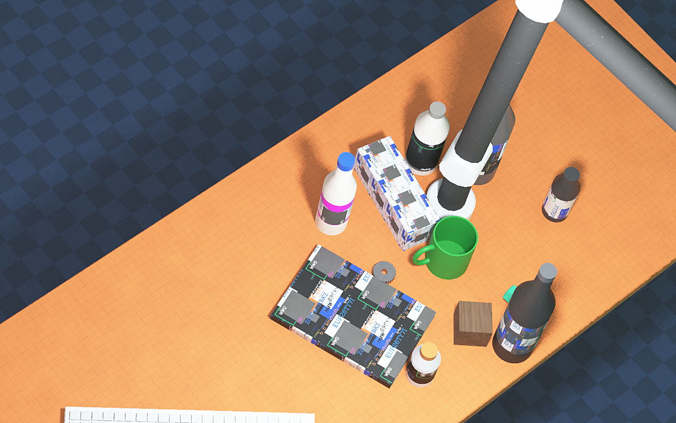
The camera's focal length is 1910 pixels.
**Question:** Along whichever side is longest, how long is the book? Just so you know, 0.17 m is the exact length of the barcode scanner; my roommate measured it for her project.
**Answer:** It comes to about 0.25 m.

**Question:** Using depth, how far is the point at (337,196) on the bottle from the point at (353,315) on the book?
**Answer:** It comes to 0.22 m.

